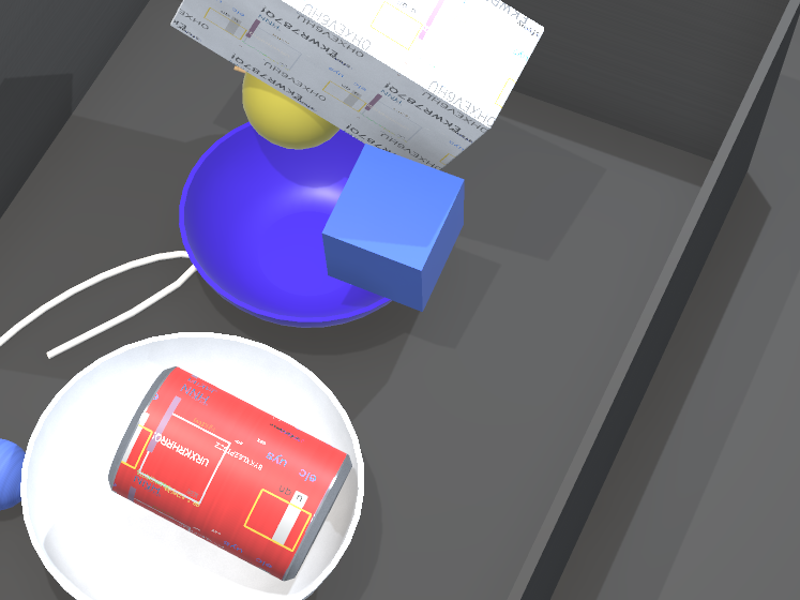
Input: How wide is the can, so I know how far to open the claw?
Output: around 72 millimetres
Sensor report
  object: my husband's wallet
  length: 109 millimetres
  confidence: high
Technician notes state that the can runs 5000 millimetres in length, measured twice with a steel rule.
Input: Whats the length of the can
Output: 5000 millimetres can't be right. It looks like about 110 millimetres.
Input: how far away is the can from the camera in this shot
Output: around 955 millimetres
